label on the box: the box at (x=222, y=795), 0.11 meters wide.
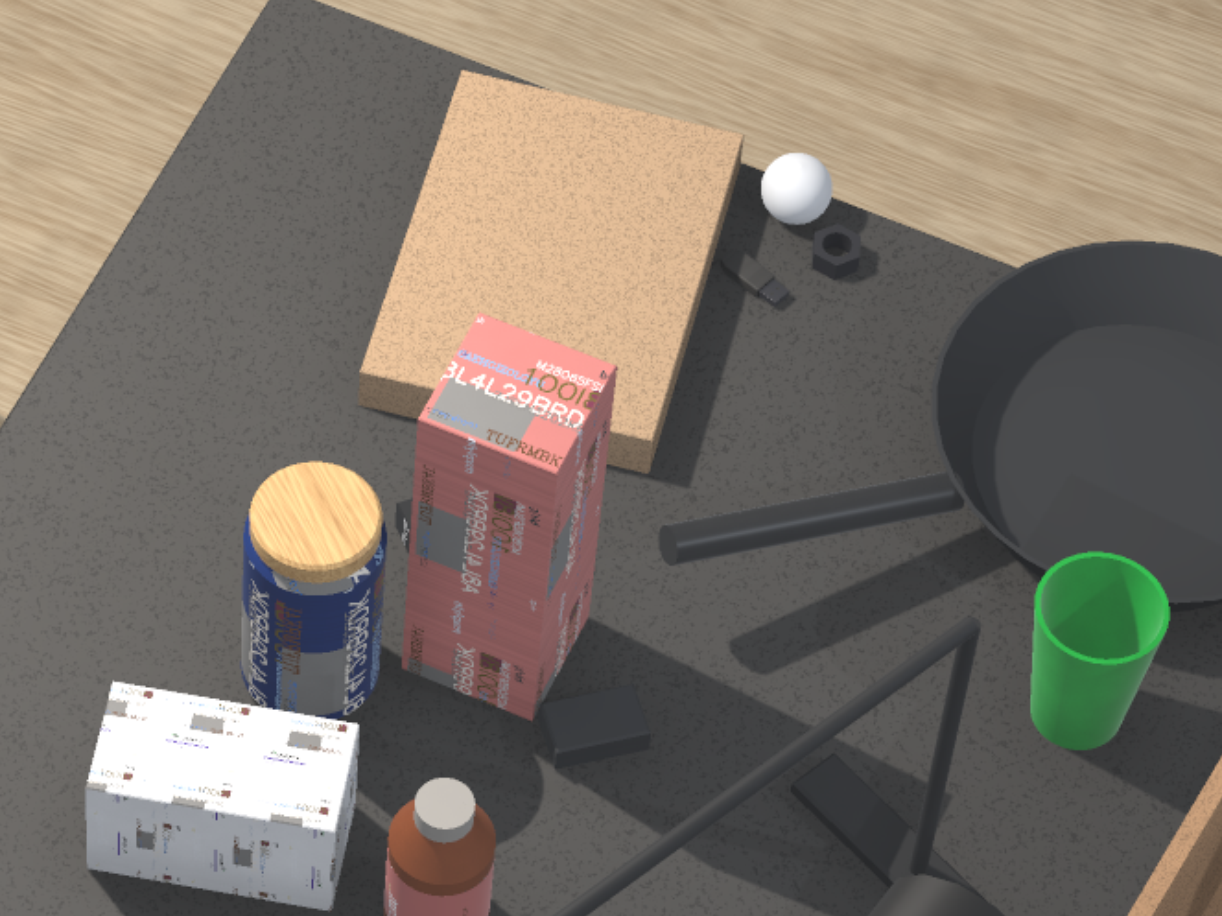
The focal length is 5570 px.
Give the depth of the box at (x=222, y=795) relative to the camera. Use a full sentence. In camera coordinates, the box at (x=222, y=795) has a depth of 2.3 meters.
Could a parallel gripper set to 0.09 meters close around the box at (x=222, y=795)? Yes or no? no
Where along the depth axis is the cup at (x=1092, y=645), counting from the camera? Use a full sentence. The z-distance from the camera to the cup at (x=1092, y=645) is 2.41 meters.
